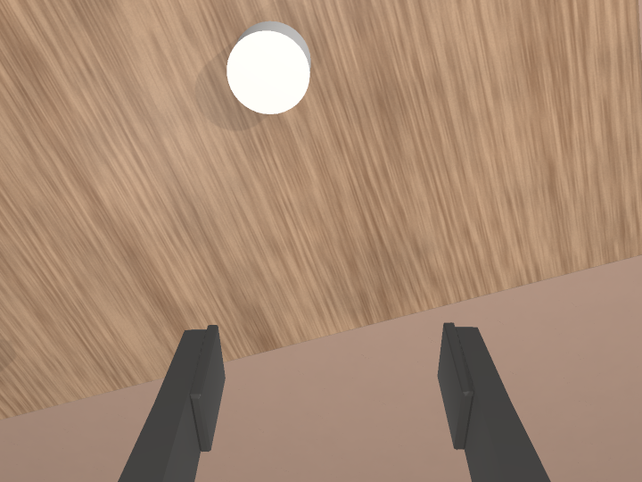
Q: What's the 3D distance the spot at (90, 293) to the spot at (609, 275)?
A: The distance from the spot at (90, 293) to the spot at (609, 275) is 1199 millimeters.
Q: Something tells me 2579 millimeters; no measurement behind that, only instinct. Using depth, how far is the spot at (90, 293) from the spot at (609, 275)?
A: The distance from the spot at (90, 293) to the spot at (609, 275) is 1199 millimeters.
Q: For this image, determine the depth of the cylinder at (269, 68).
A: The range from the camera to the cylinder at (269, 68) is 266 millimeters.
